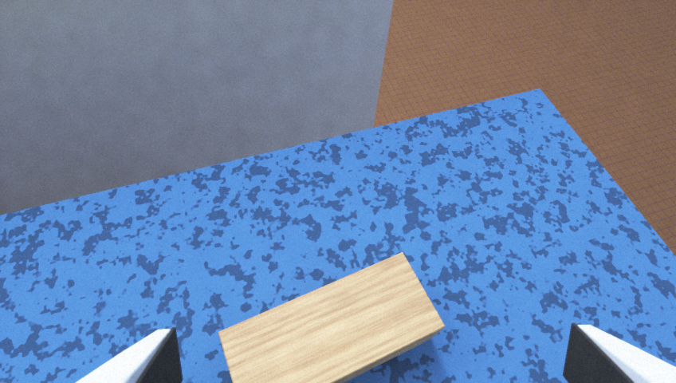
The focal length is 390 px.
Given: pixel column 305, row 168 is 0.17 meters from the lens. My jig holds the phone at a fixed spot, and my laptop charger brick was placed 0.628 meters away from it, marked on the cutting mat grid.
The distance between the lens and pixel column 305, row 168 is 0.17 meters.
